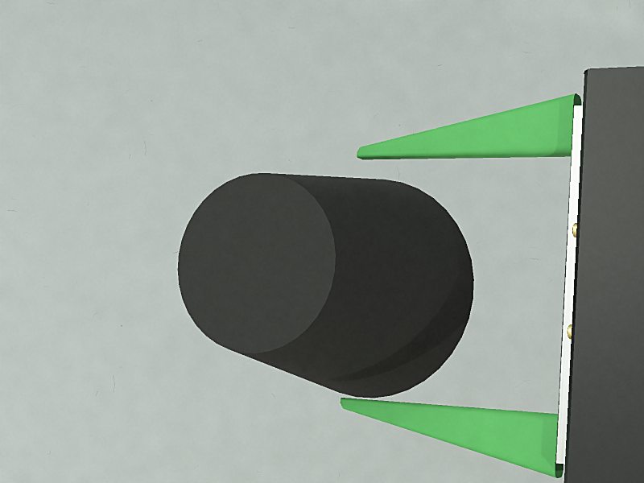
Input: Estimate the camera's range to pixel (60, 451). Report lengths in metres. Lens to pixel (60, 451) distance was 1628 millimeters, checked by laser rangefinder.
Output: 1.628
